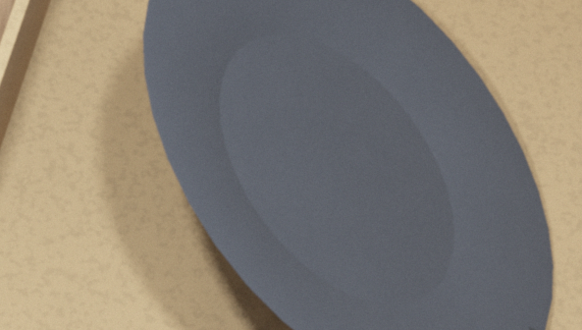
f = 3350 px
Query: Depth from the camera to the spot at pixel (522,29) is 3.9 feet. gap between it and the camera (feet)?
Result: 3.9 feet.
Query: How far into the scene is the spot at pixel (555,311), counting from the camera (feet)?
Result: About 3.6 feet.
